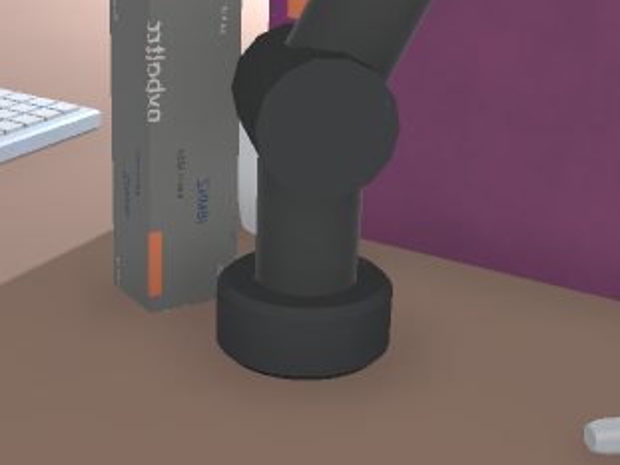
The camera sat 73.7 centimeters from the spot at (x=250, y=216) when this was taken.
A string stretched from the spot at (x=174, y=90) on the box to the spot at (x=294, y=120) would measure 9 centimeters.
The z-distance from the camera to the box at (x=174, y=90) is 60.2 centimeters.
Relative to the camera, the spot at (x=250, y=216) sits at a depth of 73.7 centimeters.
